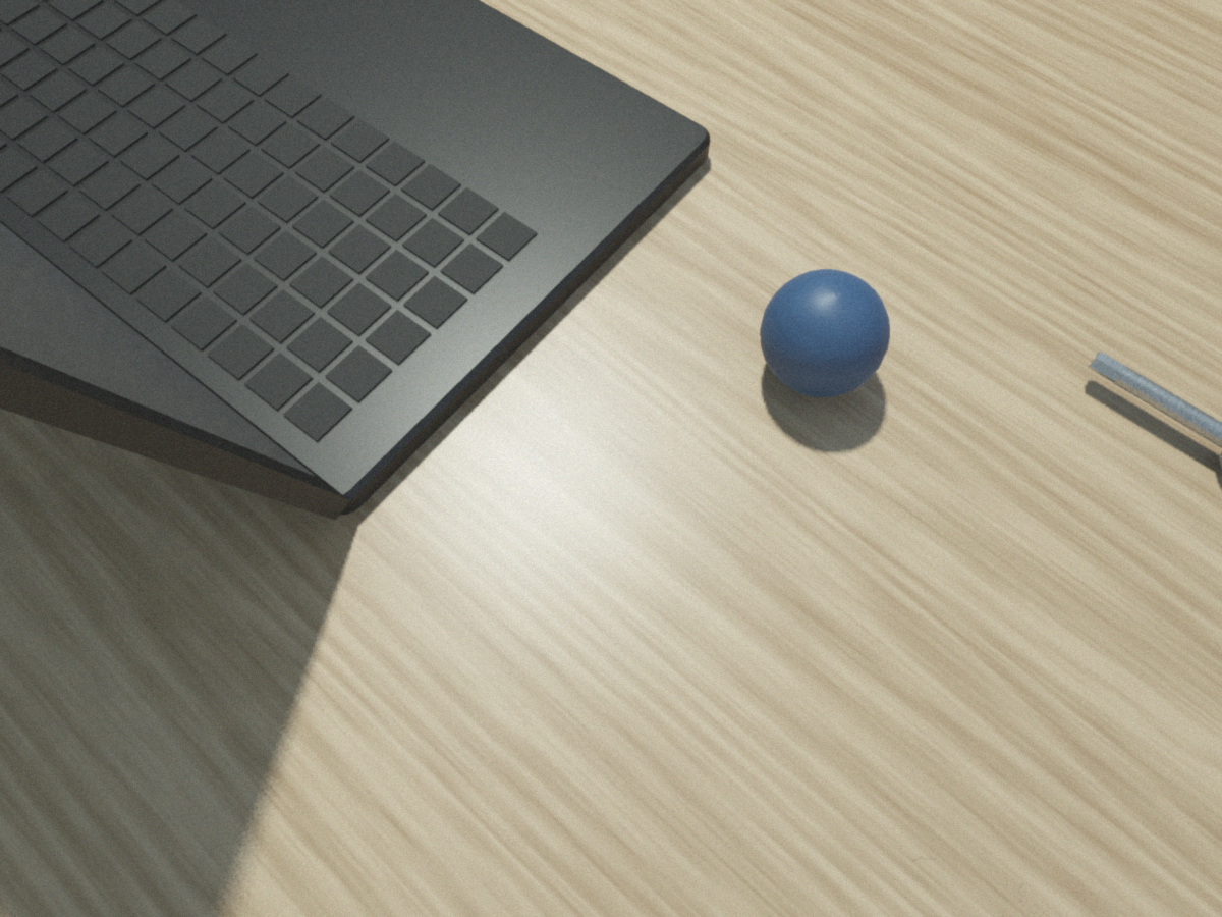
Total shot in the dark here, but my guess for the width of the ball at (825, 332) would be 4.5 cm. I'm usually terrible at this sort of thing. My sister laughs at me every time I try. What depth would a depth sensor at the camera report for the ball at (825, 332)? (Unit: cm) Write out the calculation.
Actual span ≈ 4.1 cm
Opposite edges: (760, 333), (889, 333)
Span in the image = 889 - 760 = 129 px
Focal length ≈ 950 px
Distance from the camera = focal length · actual span / span in the image = 950 · 4.1 / 129 = 30.2 cm
